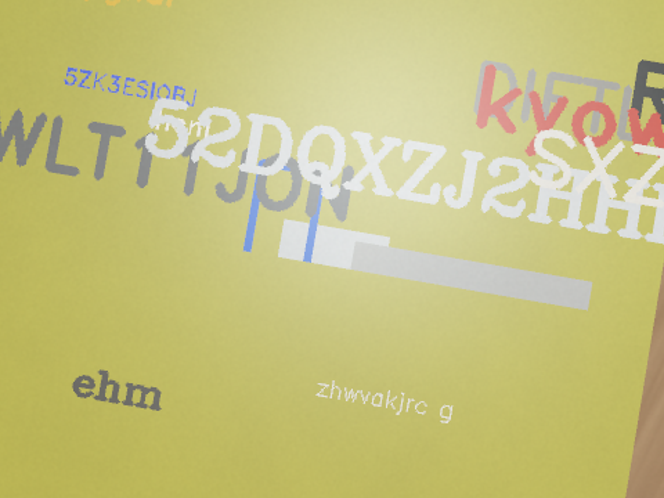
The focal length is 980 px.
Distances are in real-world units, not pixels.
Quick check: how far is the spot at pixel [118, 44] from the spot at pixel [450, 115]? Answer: Approx. 6.7 cm.
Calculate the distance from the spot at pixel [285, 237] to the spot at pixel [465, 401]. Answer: Approx. 4.8 cm.
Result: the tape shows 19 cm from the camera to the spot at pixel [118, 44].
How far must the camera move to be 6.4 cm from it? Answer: 12.6 cm.
